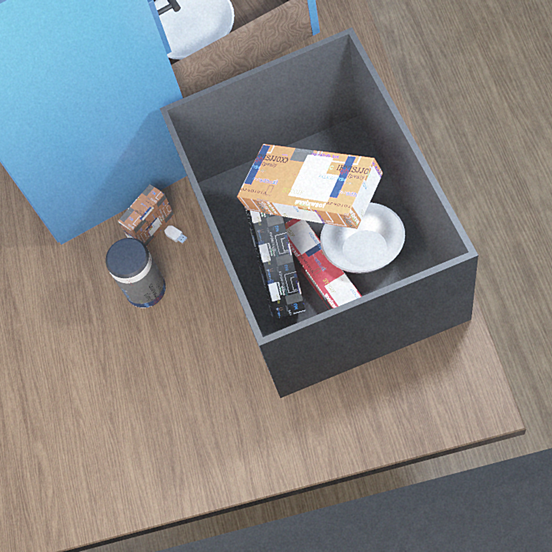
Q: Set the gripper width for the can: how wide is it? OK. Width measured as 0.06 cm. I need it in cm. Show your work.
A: 0.06 cm can't be right, so I'll go by the picture.
Depth ≈ 154.7 cm
Endpoints: (116, 283), (155, 262)
Span in pixels = √((155 − 116)² + (283 − 262)²) = 44 px
Focal length ≈ 1050 px
True span = depth × span in pixels / focal length = 154.7 × 44 / 1050 = 6.5 cm
